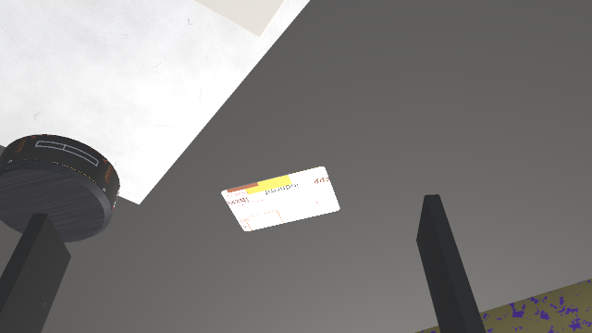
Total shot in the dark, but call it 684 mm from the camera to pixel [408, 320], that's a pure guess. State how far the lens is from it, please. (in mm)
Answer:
Roughly 545 mm.
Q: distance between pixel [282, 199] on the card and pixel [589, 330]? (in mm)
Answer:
Roughly 329 mm.
